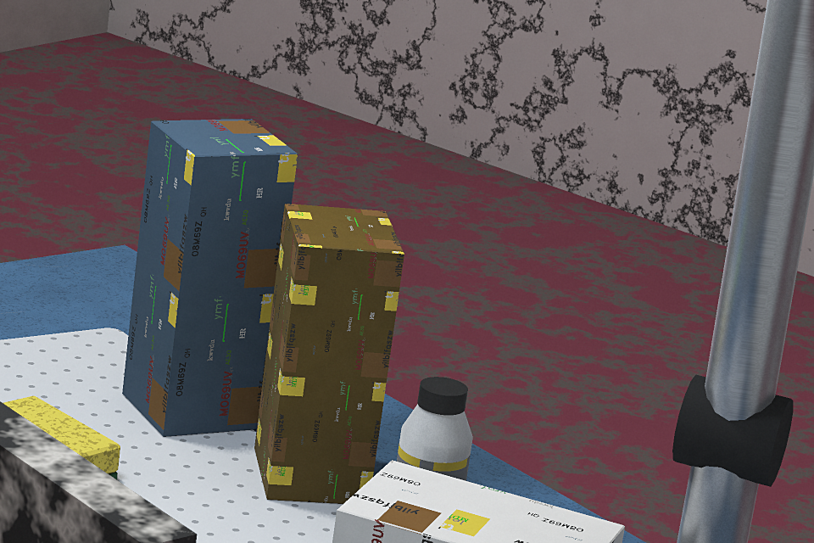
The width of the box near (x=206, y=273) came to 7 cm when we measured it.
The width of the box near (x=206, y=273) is 7 cm.
